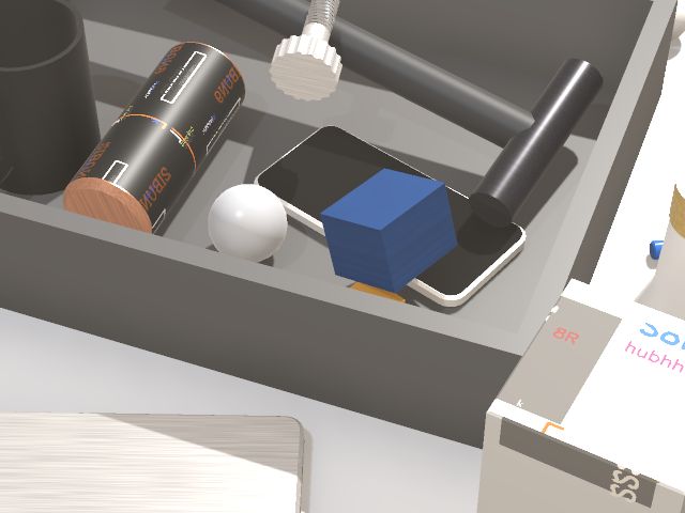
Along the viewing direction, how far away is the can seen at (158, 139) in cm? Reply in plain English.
About 85 cm from the camera.
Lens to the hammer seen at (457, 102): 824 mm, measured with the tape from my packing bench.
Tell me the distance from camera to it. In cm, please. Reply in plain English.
The depth is 82.4 cm.
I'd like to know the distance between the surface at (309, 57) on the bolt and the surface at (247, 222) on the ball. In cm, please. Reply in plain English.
Straight line: 9.3 cm.
